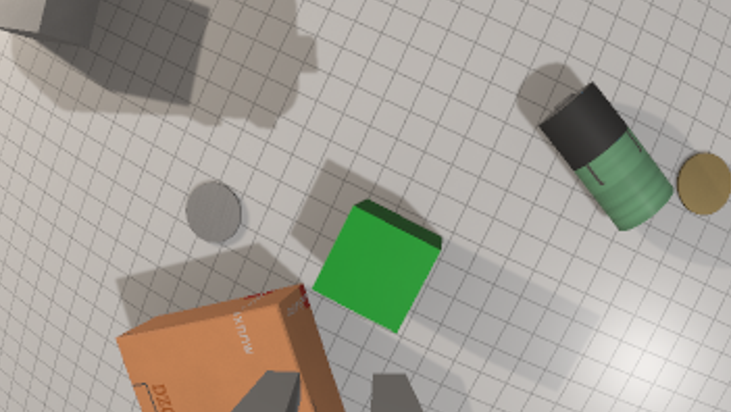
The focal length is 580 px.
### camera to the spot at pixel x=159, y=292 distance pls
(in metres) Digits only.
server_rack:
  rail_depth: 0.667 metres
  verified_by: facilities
0.241

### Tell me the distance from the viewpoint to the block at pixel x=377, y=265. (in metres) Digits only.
0.193

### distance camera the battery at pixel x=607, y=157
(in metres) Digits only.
0.185

